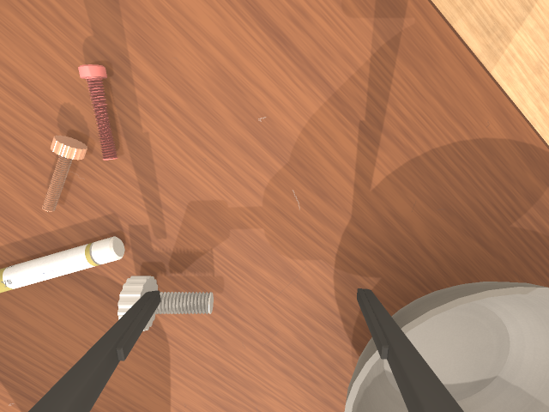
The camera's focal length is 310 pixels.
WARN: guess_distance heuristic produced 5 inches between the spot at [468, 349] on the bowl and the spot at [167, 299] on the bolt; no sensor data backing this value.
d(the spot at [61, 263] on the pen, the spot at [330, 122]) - 5 inches
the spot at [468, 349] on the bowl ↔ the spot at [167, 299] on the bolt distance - 6 inches
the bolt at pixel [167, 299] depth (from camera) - 6 inches
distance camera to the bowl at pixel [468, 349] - 6 inches
